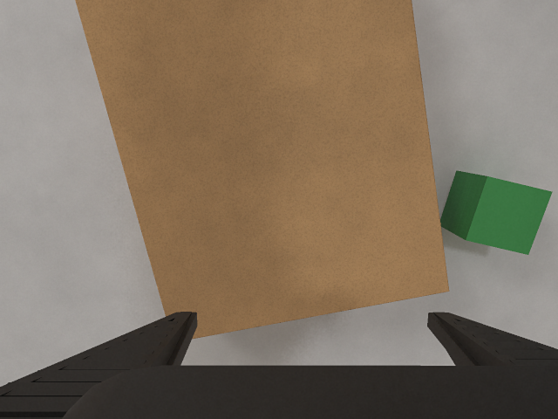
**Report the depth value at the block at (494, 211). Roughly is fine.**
About 22 centimeters.

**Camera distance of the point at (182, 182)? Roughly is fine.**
About 21 centimeters.

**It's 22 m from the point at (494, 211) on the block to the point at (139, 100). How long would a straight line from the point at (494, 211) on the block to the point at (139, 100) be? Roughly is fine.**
Roughly 22 centimeters. The 22 m figure must have the wrong number or unit.

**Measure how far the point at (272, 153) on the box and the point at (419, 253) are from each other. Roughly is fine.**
About 10 centimeters.

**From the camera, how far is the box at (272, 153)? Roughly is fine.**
About 21 centimeters.

